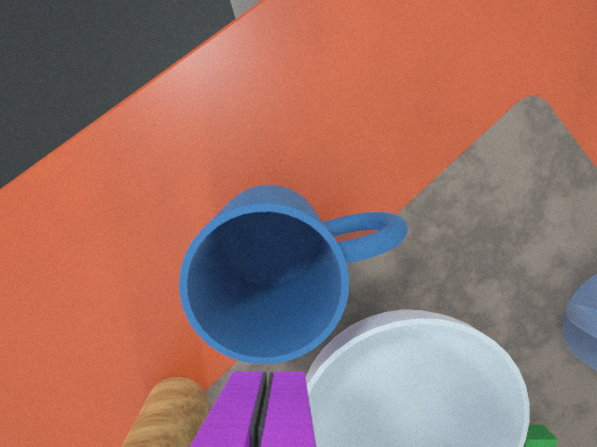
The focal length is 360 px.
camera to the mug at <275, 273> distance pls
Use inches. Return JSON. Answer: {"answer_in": 8.9}
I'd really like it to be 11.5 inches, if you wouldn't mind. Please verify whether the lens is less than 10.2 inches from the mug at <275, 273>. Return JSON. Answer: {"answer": true}
